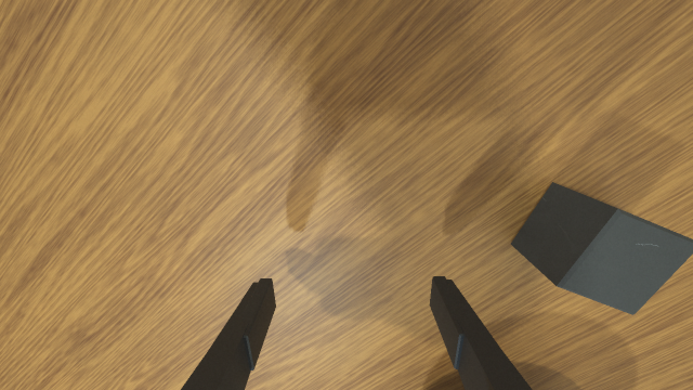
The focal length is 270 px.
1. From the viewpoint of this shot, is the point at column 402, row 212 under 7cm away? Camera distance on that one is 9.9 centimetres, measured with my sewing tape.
No.
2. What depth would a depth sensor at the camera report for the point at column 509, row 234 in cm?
10cm.
